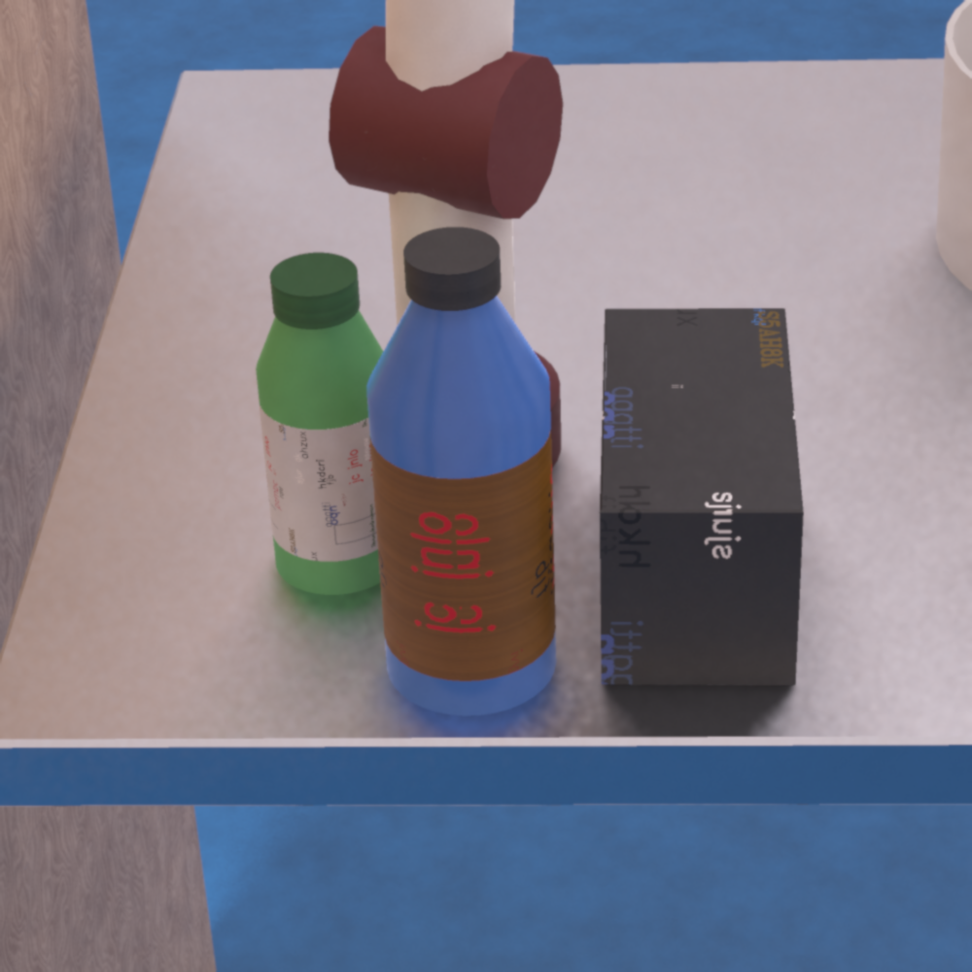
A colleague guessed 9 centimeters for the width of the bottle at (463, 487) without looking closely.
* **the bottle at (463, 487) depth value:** 79 centimeters
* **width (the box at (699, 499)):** 6.5 centimeters
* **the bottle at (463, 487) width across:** 5.8 centimeters
